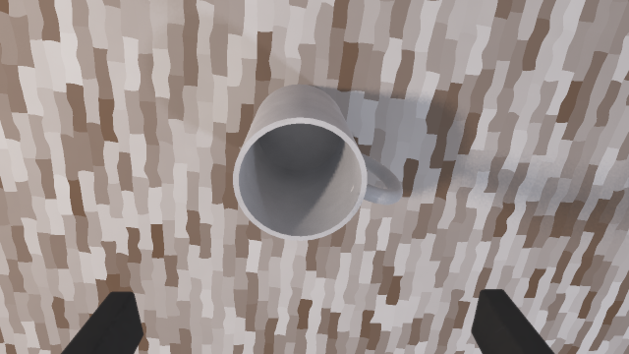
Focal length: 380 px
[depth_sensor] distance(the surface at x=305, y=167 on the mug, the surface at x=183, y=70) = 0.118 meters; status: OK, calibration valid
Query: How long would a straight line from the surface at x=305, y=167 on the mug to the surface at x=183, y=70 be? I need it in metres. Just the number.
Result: 0.118
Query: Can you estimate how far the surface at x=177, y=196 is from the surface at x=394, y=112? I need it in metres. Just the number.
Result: 0.192
